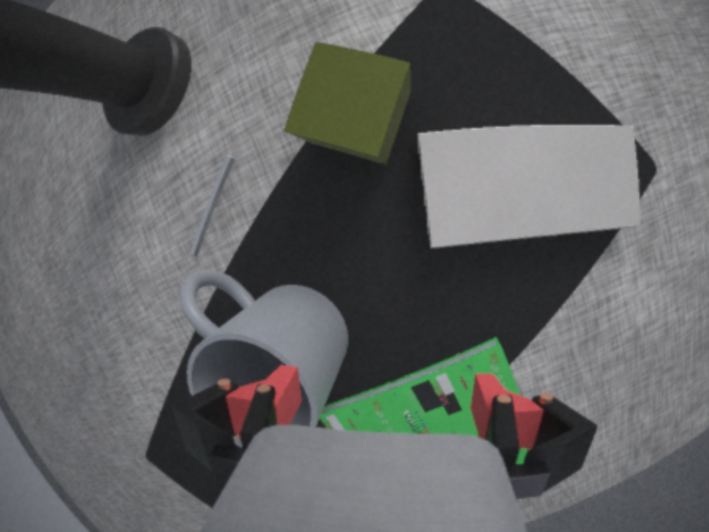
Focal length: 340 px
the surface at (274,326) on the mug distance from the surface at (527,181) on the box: 162 millimetres
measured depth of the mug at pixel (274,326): 171 millimetres
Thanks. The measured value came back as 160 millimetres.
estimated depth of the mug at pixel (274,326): 160 millimetres
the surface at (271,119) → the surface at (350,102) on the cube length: 78 millimetres
